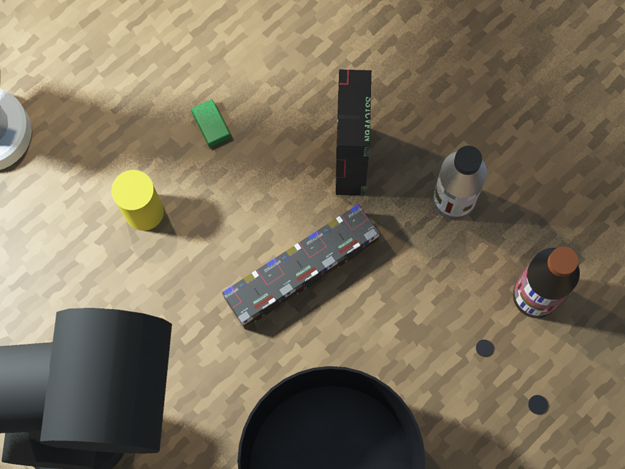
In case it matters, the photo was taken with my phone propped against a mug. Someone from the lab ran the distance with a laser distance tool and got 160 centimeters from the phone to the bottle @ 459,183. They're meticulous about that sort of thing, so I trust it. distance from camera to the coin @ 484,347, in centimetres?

The depth is 168.6 cm.

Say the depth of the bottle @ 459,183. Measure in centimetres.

The camera is 160 cm from the bottle @ 459,183.

